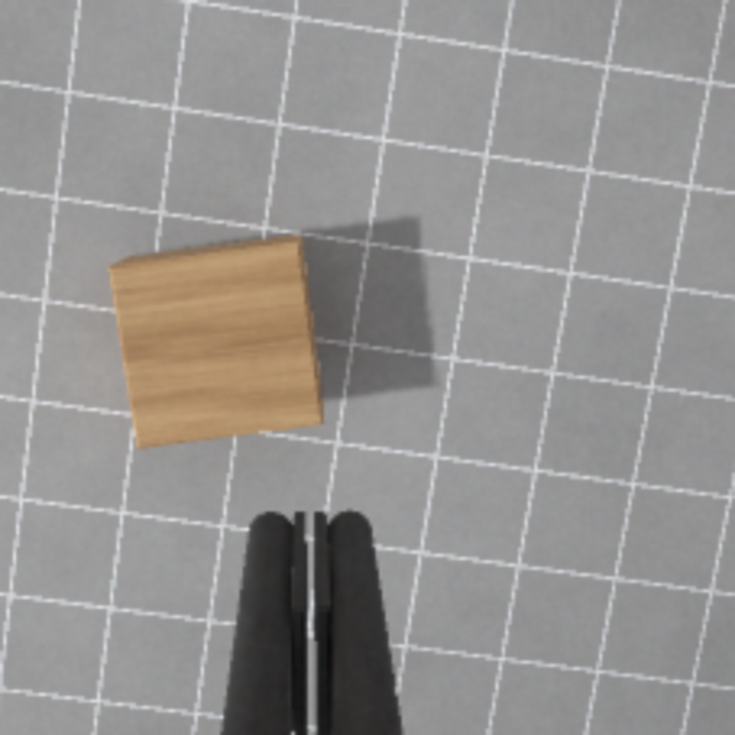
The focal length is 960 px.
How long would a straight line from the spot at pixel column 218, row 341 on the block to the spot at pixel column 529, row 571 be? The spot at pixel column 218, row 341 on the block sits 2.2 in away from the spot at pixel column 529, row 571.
2.2 in
